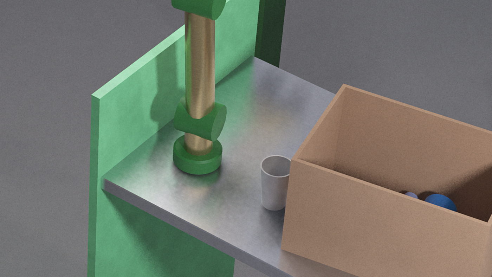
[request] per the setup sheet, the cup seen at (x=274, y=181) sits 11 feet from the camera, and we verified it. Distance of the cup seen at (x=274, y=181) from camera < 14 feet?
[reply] yes
